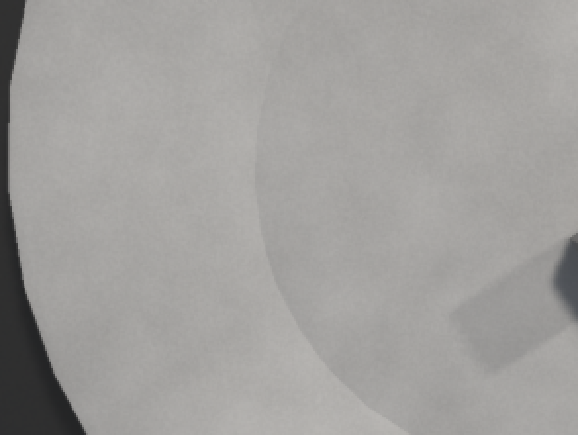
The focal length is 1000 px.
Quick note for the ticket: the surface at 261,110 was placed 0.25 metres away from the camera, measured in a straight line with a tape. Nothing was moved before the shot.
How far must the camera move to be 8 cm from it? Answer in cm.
Going by the figure you gave, it's 17 cm.
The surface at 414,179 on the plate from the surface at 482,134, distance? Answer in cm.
Straight line: 2 cm.
